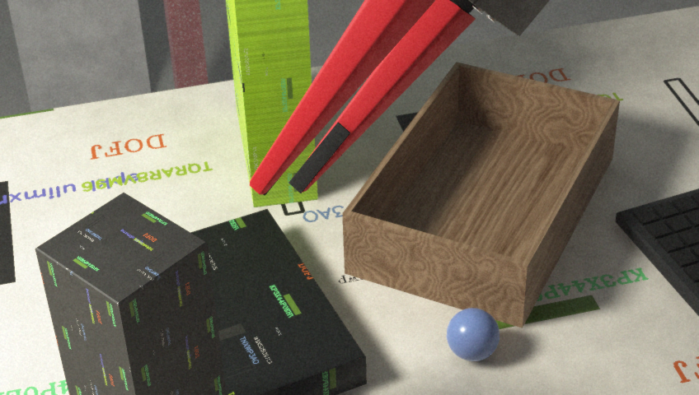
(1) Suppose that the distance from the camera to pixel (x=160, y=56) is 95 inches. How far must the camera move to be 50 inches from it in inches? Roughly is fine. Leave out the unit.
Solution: 45
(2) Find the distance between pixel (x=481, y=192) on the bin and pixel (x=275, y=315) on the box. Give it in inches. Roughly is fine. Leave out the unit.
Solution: 8
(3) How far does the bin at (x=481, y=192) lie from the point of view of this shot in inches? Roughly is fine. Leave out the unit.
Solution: 37
